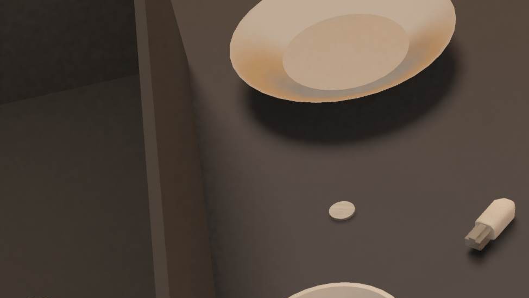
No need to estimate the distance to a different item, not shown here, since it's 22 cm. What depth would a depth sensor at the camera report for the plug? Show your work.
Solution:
True size ≈ 1.7 cm
Edge pixels: (480, 215), (500, 233)
Size in the image = sqrt((500 - 480)^2 + (233 - 215)^2) = 27 px
Focal length ≈ 1580 px
Distance = focal length * true size / size in the image = 1580 * 1.7 / 27 = 99.5 cm
